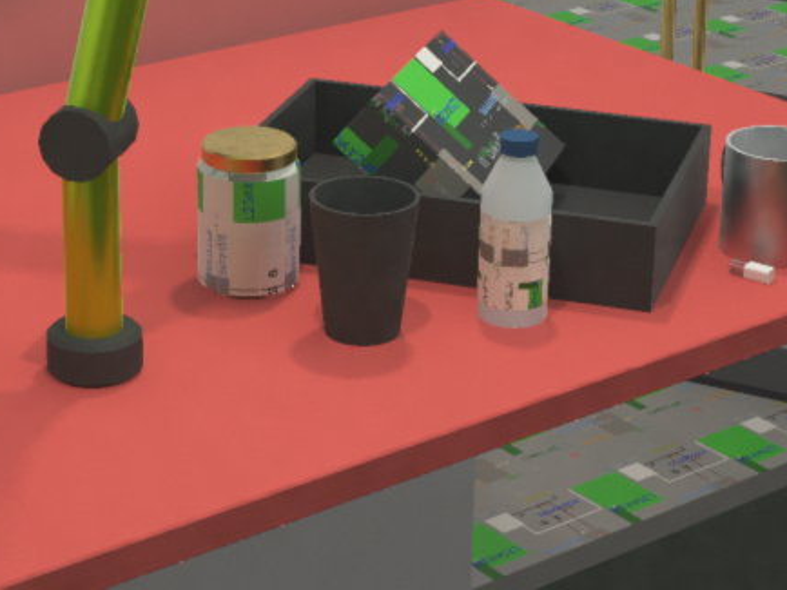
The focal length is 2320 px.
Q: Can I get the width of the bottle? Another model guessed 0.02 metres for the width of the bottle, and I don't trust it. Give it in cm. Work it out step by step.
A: Distance from the camera ≈ 181.7 cm
Edges: (481, 227), (550, 230)
Span in the image = √((550 − 481)² + (230 − 227)²) = 69 px
True span = distance from the camera × span in the image / focal length = 181.7 × 69 / 2320 = 5.4 cm
